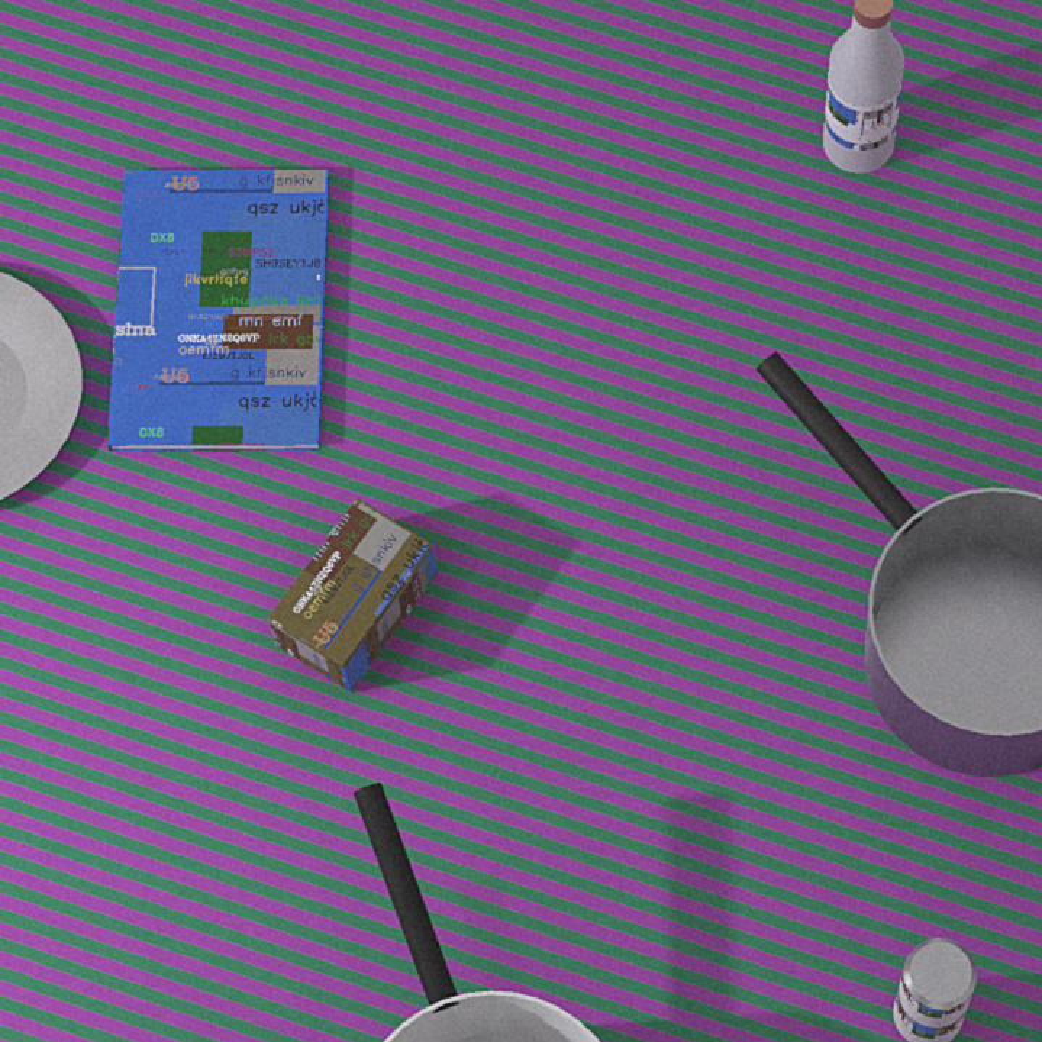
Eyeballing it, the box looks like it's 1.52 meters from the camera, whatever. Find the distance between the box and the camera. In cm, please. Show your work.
Physical size ≈ 8.6 cm
Edge pixels: (309, 562), (397, 626)
Apparent size = √((397 − 309)² + (626 − 562)²) = 109 px
Focal length ≈ 3400 px
Depth = focal length × physical size / apparent size = 3400 × 8.6 / 109 = 268.3 cm
